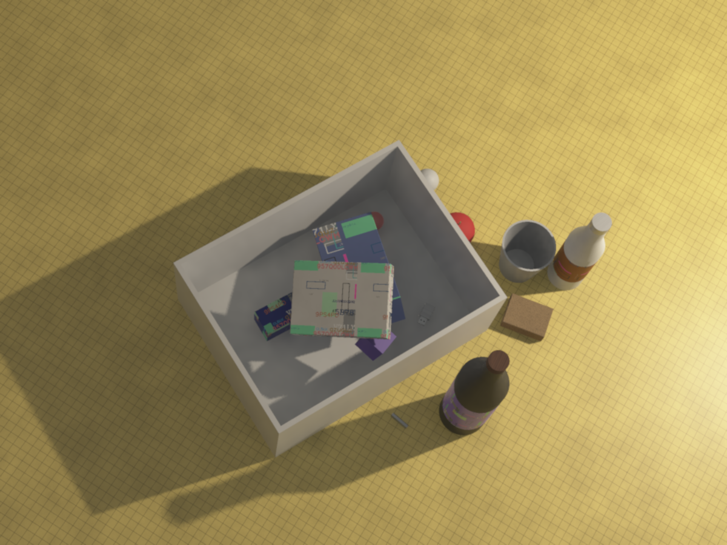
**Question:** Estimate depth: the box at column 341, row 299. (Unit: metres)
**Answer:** Roughly 1.93 m.

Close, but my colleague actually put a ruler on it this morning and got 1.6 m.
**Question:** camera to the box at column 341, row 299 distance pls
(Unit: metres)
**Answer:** You said it's 1.6 m.

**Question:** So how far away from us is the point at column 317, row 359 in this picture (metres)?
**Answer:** 1.73 m.

